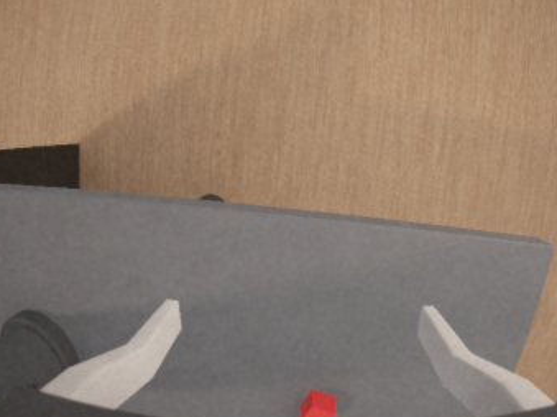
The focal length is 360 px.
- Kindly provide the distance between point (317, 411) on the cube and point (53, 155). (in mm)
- ~932 millimeters
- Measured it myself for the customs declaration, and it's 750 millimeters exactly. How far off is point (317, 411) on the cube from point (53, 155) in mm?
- 750 millimeters
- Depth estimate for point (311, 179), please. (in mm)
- ~771 millimeters
